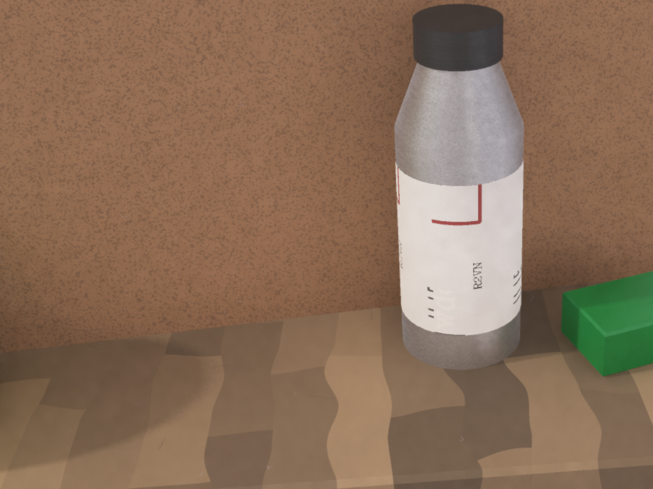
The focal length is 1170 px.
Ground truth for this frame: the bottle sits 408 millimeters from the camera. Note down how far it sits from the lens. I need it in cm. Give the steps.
Depth = 40.8 cm (as stated)
So the depth is 40.8 cm.
